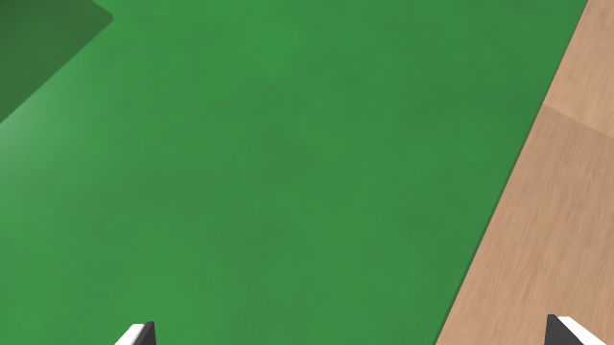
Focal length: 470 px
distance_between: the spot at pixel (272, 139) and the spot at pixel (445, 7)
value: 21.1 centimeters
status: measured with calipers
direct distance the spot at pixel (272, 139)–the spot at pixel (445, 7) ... 21.1 centimeters
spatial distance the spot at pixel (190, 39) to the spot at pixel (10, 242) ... 19.3 centimeters
